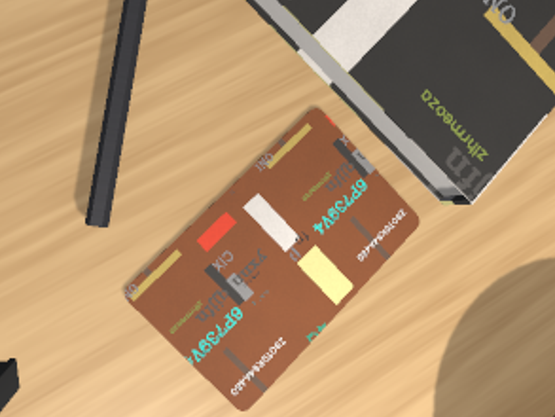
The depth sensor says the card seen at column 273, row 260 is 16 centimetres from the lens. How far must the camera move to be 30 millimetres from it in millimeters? 130 millimetres
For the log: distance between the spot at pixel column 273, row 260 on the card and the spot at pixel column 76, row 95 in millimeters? ~66 millimetres
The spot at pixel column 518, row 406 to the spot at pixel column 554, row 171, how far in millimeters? ~71 millimetres
